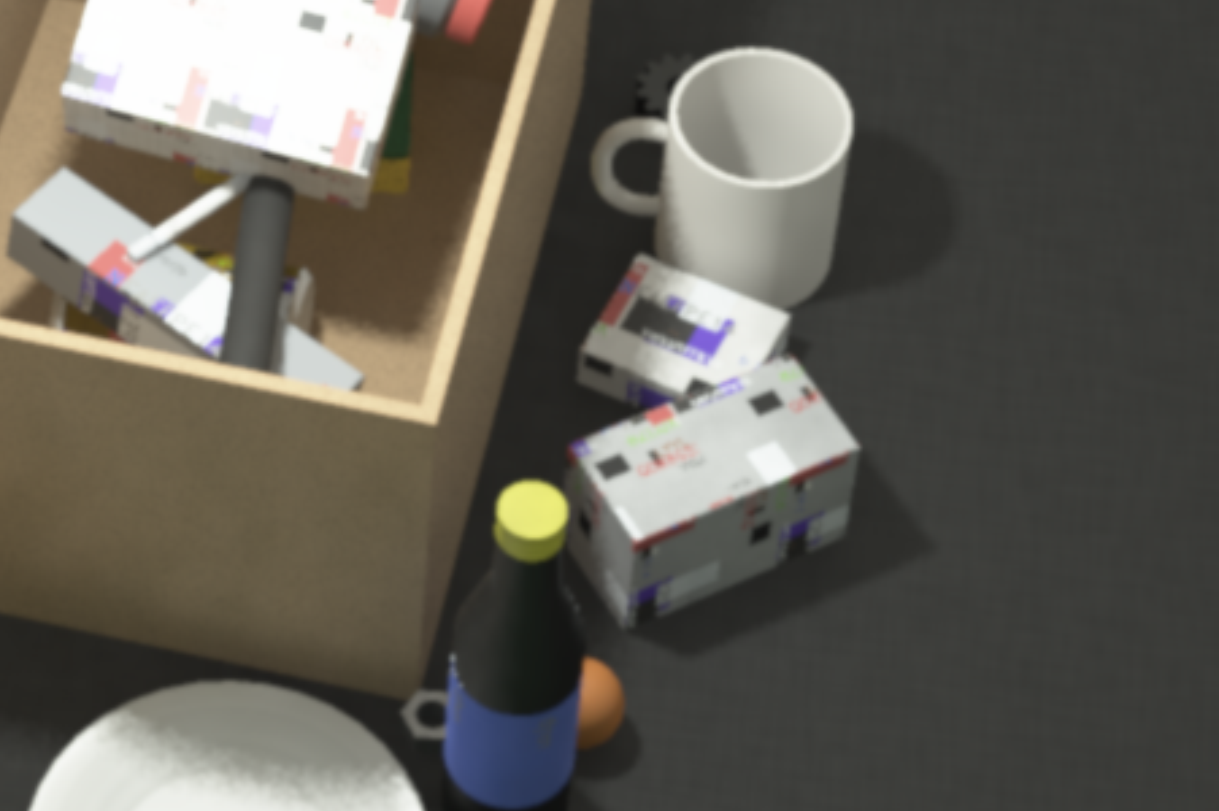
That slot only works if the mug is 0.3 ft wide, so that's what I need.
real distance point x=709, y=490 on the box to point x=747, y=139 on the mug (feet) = 0.9
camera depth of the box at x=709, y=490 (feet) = 7.6
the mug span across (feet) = 0.4
